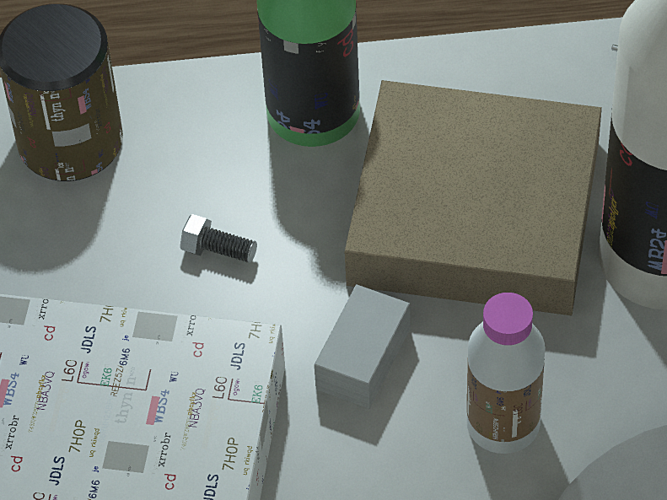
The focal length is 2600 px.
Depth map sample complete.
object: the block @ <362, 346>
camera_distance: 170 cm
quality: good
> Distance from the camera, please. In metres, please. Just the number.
1.7
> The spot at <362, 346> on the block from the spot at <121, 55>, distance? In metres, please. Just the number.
1.39
